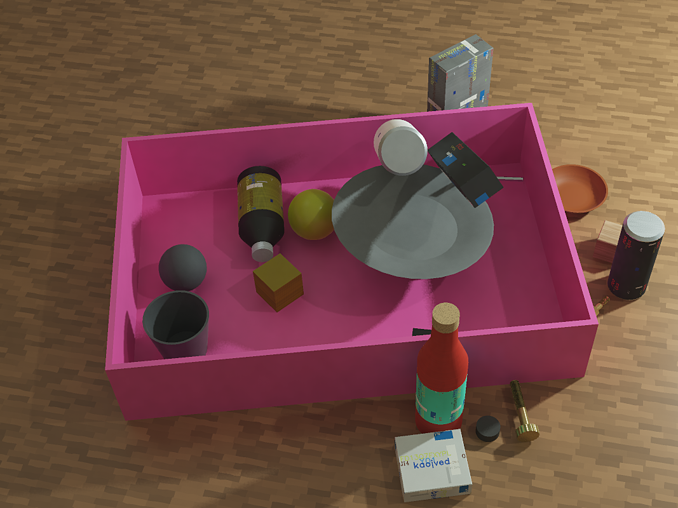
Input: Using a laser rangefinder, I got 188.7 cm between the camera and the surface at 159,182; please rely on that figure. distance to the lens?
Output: Depth: 188.7 cm.
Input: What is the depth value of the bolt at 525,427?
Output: The depth is 153.3 cm.
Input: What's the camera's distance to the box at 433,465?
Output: 150.3 cm.
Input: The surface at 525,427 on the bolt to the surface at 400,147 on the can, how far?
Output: Straight line: 48.6 cm.
